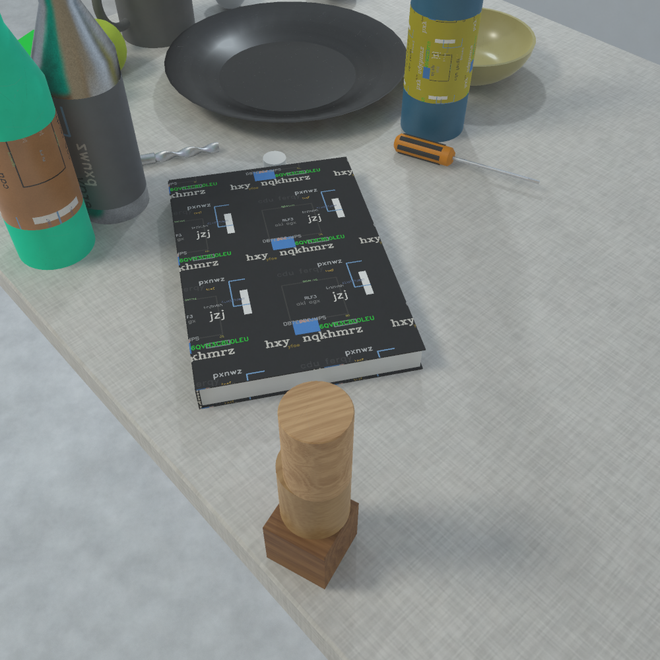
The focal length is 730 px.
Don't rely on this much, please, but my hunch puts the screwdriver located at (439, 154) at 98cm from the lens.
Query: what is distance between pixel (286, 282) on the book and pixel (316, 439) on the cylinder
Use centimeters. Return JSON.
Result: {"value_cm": 23}
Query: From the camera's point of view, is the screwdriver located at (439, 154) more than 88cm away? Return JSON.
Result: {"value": false}
